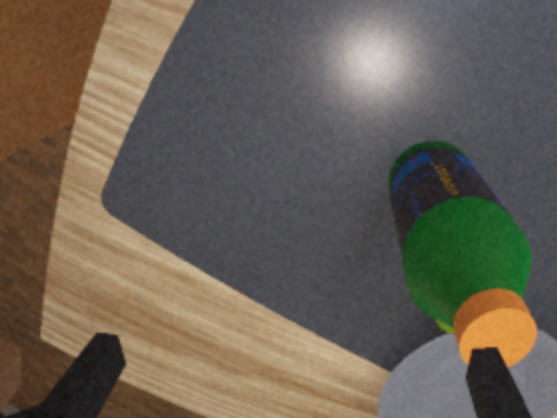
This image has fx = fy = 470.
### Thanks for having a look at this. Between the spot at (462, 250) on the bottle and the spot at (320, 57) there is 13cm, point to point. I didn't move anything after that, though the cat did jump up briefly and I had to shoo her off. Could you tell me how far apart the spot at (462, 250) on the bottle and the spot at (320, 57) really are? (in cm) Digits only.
13

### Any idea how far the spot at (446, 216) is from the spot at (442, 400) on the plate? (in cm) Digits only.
21.1

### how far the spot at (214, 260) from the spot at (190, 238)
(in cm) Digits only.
2

